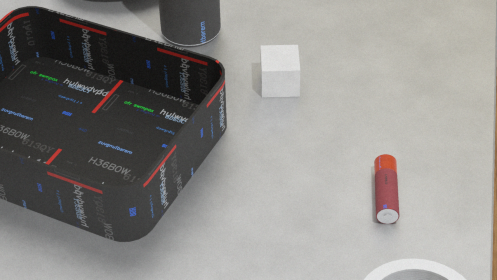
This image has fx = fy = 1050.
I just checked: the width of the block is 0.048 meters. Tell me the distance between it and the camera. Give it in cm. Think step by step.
Physical size: about 4.8 cm (as stated)
Endpoints: (260, 71), (299, 70)
Apparent size = sqrt((299 - 260)^2 + (71 - 70)^2) = 39 px
Depth = focal length * physical size / apparent size = 1050 * 4.8 / 39 = 129.2 cm
